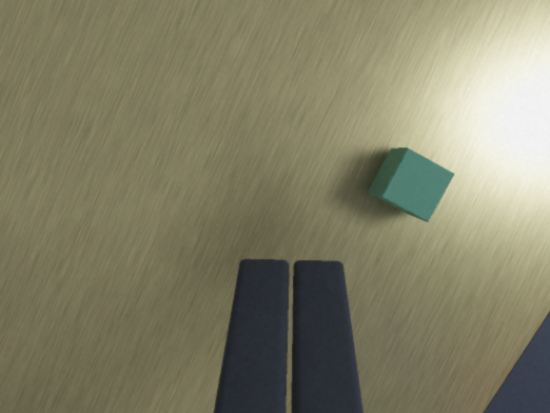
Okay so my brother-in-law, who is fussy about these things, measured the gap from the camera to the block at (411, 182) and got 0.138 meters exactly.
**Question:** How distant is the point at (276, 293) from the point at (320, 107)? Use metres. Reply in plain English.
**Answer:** Measured in 3D, the distance from the point at (320, 107) to the point at (276, 293) is 0.094 meters.

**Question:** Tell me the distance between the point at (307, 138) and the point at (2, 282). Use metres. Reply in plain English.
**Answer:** The straight-line distance between the point at (307, 138) and the point at (2, 282) is 0.114 meters.

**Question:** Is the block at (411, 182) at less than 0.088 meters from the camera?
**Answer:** nope

